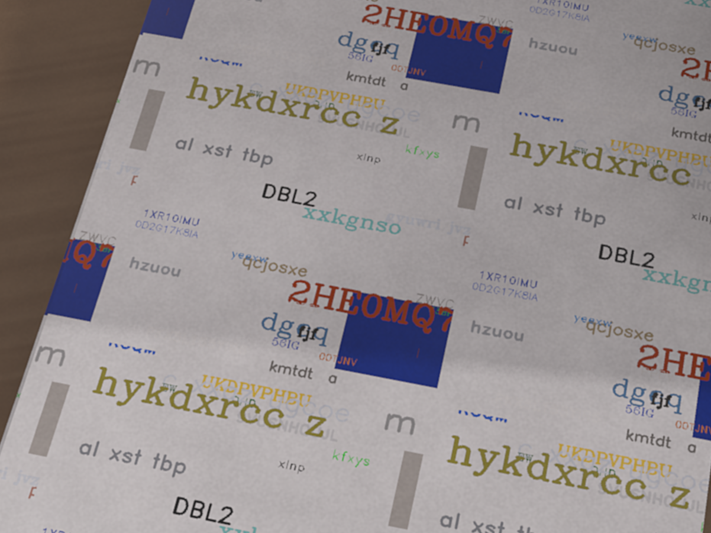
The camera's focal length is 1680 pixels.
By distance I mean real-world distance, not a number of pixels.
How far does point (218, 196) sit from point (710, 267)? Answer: ~104mm
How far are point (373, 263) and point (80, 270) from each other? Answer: That's roughly 61mm.
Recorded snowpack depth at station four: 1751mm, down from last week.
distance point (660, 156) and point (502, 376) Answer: They're about 63mm apart.
